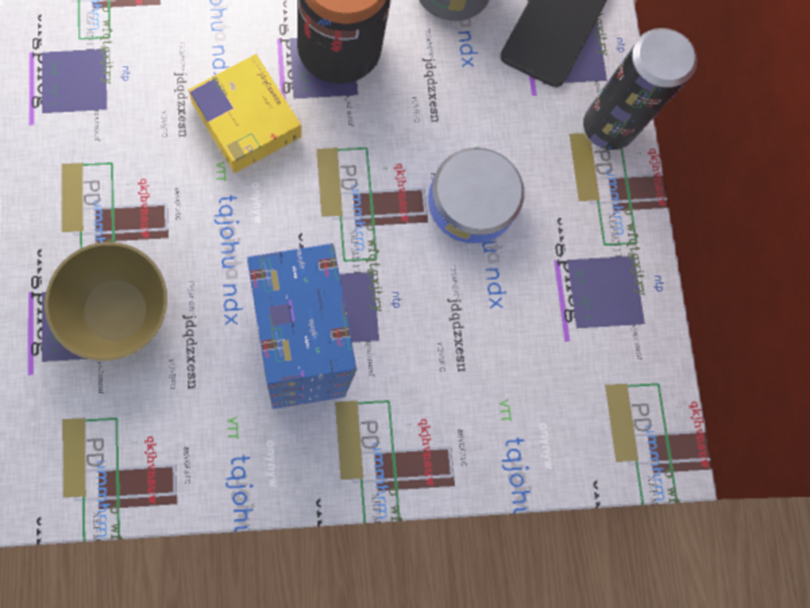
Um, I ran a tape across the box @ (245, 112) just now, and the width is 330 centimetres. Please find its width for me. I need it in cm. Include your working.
330 centimetres can't be right, so I'll go by the picture.
Distance from the camera ≈ 80.1 cm
Opposite edges: (211, 133), (279, 92)
Apparent size = sqrt((279 - 211)^2 + (133 - 92)^2) = 79 px
Focal length ≈ 850 px
True size = distance from the camera * apparent size / focal length = 80.1 * 79 / 850 = 7.4 cm
